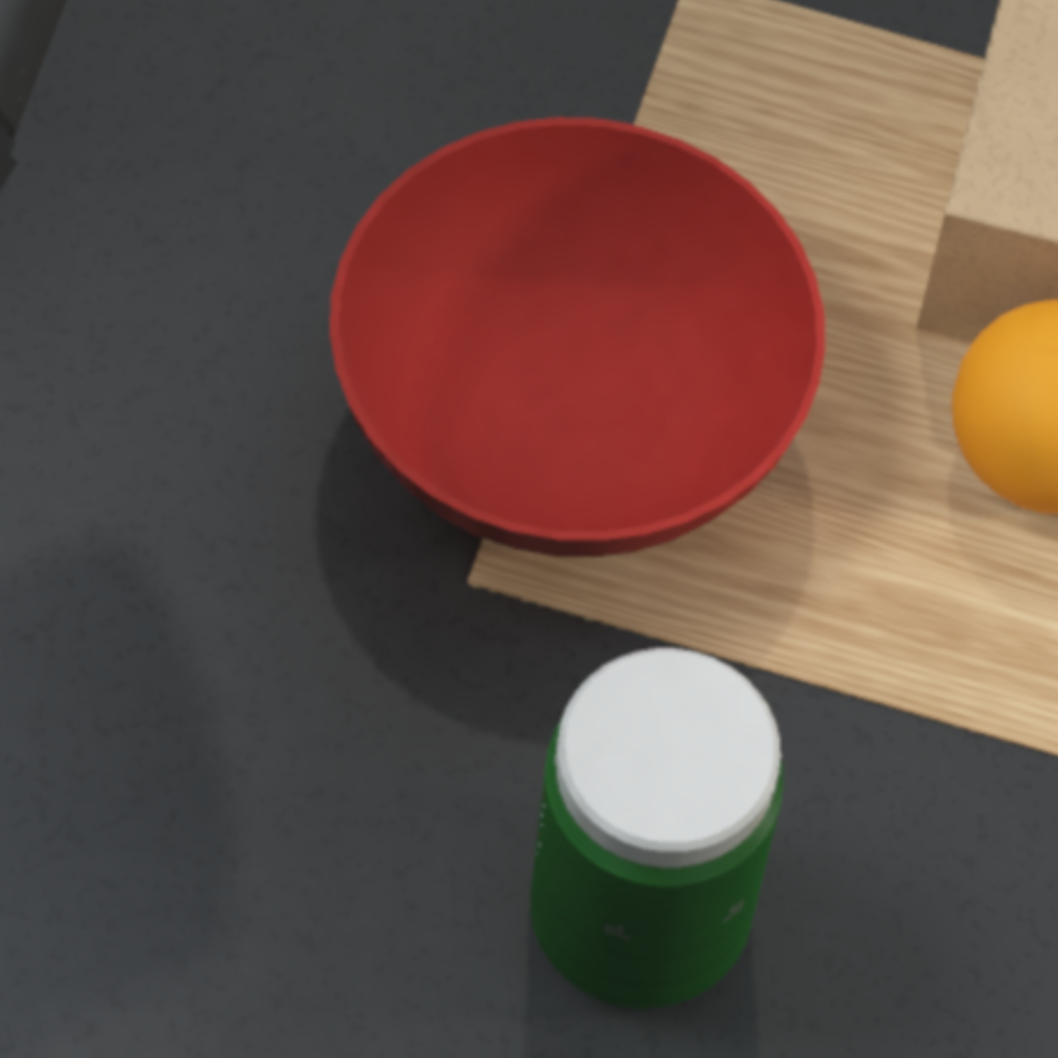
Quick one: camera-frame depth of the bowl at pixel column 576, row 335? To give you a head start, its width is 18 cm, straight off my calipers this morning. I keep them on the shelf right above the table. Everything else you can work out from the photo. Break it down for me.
True span ≈ 18.0 cm (given)
Edges: (331, 337), (825, 337)
Span in the image = 825 - 331 = 494 px
Focal length ≈ 3880 px
Distance from the camera = focal length · true span / span in the image = 3880 · 18.0 / 494 = 141.4 cm
